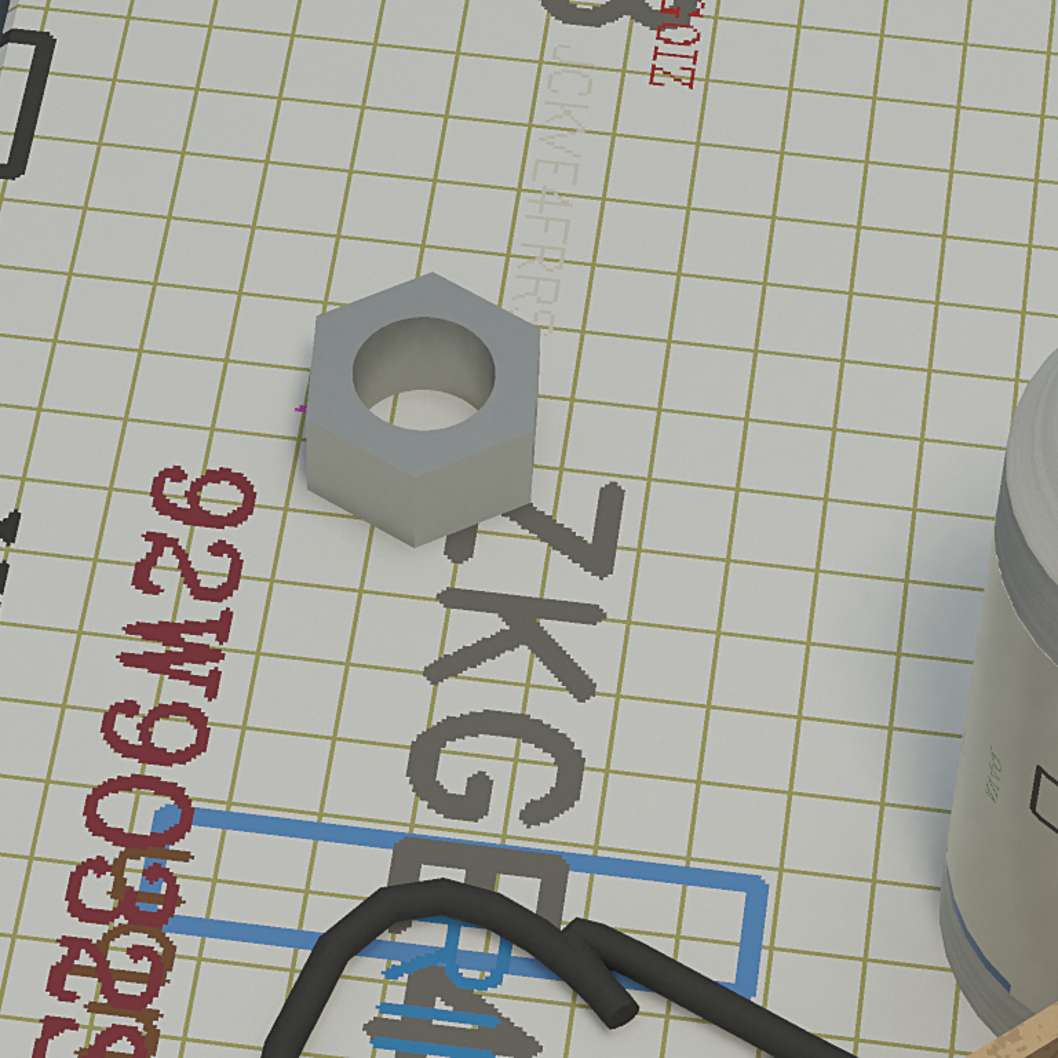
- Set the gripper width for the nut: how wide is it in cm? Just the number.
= 3.9
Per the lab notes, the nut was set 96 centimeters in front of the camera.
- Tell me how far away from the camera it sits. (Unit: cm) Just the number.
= 96
